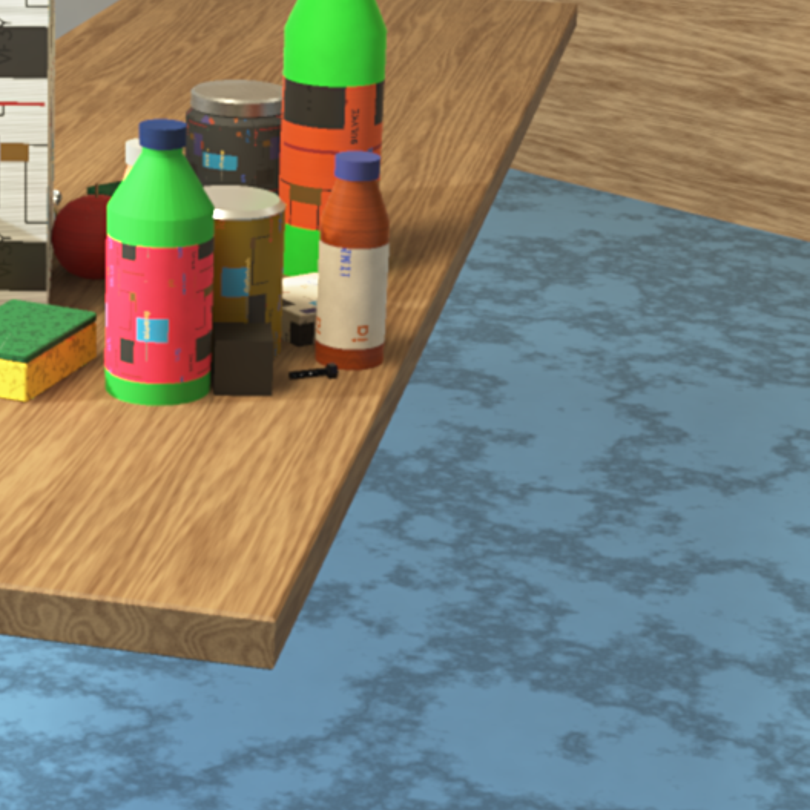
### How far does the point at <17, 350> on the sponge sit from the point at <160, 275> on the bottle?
0.1 m.

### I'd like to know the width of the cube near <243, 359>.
0.04 m.

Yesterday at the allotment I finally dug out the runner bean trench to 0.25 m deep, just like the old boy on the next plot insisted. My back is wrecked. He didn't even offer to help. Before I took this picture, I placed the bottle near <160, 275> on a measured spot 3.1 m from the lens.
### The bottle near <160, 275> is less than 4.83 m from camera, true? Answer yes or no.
Yes.

